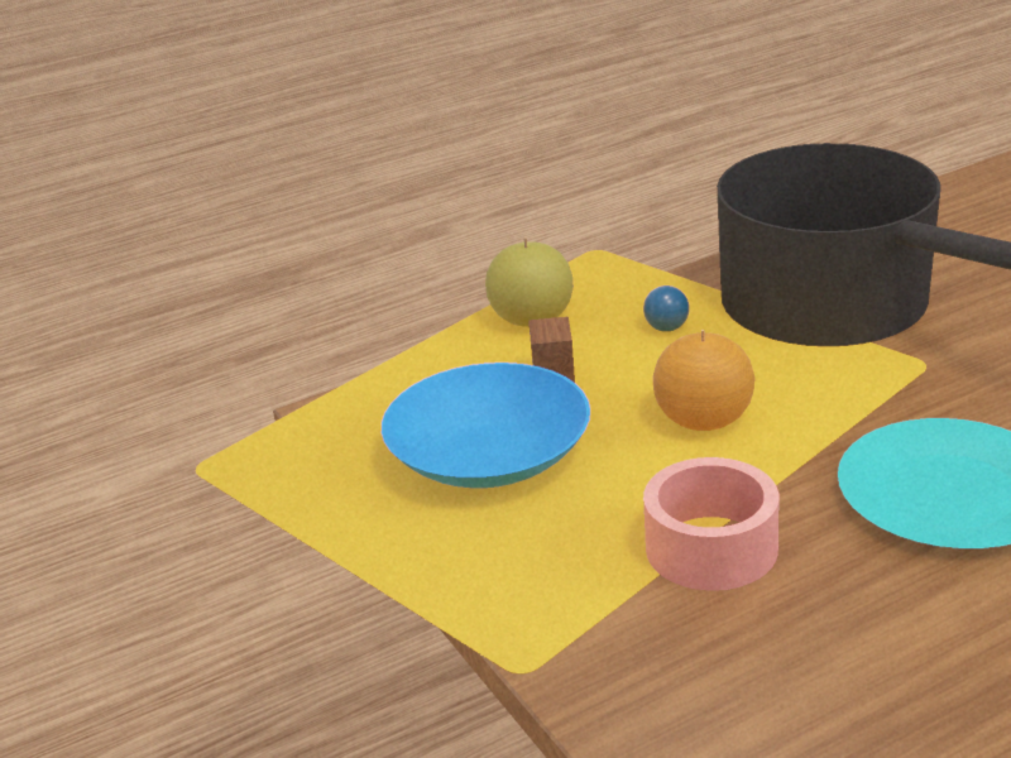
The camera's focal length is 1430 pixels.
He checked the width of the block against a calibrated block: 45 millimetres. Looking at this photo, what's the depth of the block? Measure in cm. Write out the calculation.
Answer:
Actual size ≈ 4.5 cm (from the question)
Edge pixels: (532, 352), (571, 349)
Size in the image = √((571 − 532)² + (352 − 349)²) = 39 px
Distance = focal length × actual size ÷ size in the image = 1430 × 4.5 ÷ 39 = 165.0 cm
